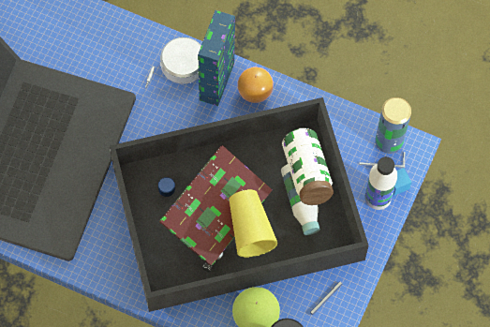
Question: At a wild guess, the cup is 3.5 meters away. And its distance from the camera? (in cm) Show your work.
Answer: True size ≈ 6.0 cm
Edge pixels: (233, 228), (266, 217)
Size in the image = √((266 − 233)² + (228 − 217)²) = 35 px
Focal length ≈ 1520 px
Distance from the camera = focal length × true size ÷ size in the image = 1520 × 6.0 ÷ 35 = 260.6 cm
